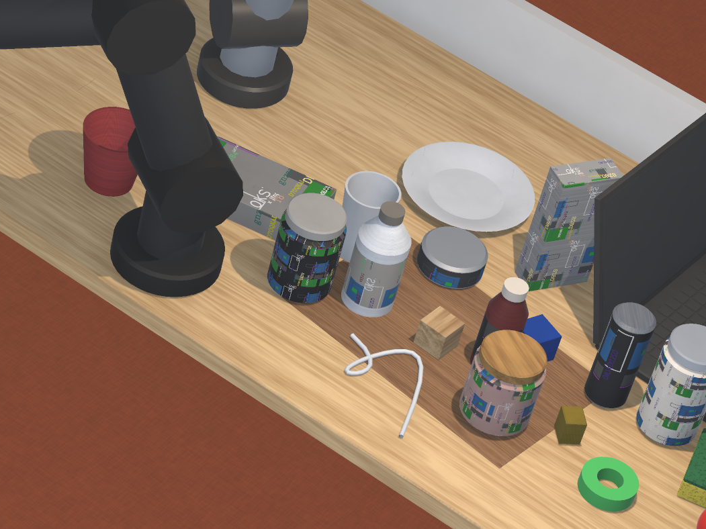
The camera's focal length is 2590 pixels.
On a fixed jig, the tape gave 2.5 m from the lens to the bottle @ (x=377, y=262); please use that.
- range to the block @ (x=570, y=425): 2.45 m
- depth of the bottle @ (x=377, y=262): 2.5 m
